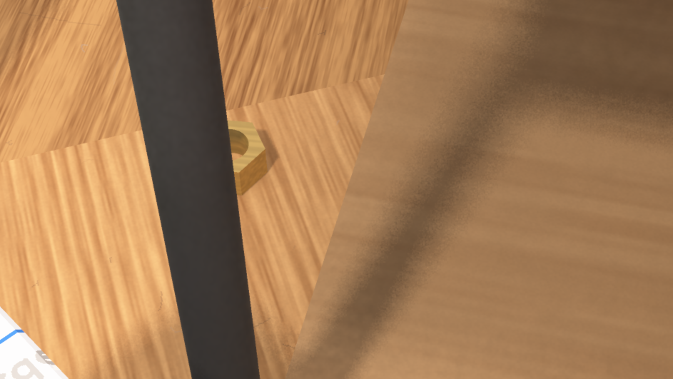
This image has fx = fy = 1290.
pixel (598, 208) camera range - 0.295m
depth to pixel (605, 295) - 0.279m
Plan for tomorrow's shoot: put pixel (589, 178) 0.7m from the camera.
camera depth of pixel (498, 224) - 0.293m
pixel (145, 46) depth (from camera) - 0.154m
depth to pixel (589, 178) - 0.301m
